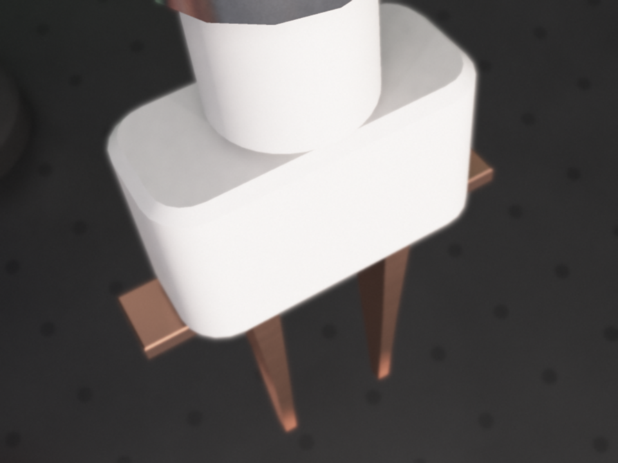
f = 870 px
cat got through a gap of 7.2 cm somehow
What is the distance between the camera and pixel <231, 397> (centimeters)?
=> 53 cm
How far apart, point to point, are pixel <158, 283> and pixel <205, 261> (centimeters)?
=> 5 cm
